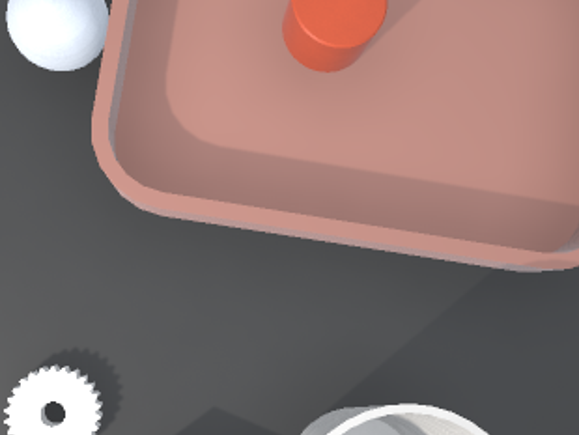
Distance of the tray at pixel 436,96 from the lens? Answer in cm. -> 36
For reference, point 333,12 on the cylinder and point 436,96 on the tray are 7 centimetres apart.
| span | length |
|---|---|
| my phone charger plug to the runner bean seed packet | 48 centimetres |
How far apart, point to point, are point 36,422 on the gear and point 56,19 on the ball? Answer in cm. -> 16
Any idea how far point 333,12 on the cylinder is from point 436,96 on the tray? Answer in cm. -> 7
